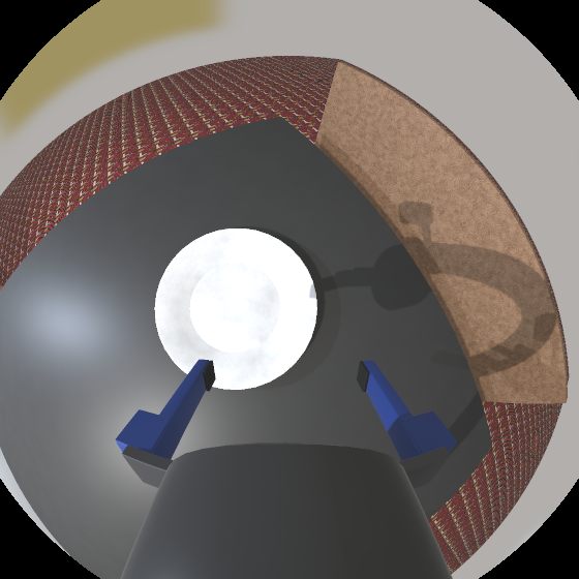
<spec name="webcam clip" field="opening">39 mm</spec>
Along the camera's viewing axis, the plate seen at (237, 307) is 310 mm out.
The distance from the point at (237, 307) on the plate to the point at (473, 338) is 651 mm.
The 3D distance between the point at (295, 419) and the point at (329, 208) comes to 371 mm.
